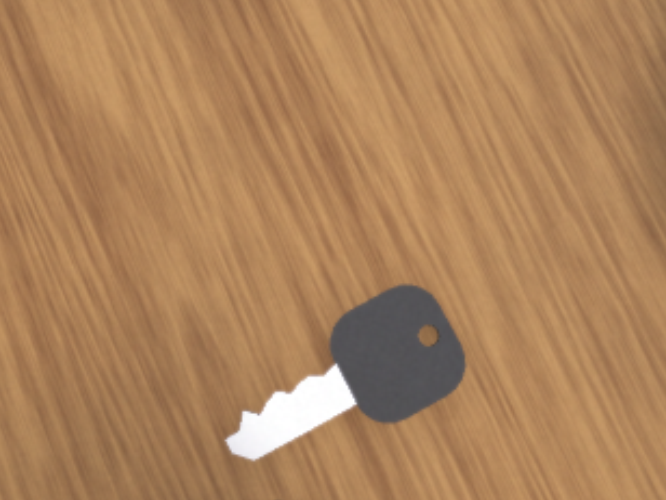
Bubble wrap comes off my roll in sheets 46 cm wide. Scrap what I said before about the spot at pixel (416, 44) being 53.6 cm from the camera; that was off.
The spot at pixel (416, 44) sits 17.8 cm from the camera.
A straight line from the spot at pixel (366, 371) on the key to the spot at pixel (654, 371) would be 5.6 cm long.
